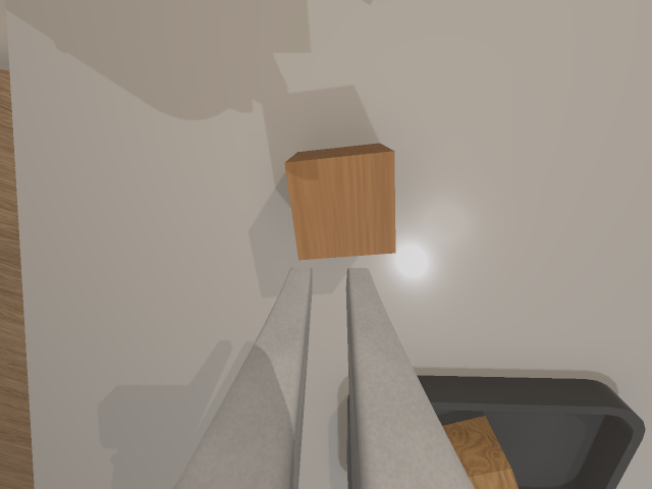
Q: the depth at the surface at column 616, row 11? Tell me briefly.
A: Maybe 15.4 centimeters.
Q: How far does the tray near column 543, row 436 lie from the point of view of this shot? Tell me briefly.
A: 26.3 centimeters, roughly.
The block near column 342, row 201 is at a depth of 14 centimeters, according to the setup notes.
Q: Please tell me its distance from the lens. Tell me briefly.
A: Based on your figure, 14 centimeters.
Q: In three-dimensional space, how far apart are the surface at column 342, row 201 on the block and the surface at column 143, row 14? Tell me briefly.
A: I get 14.4 centimeters.
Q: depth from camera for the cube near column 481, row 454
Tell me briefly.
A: It's 22.6 centimeters away.
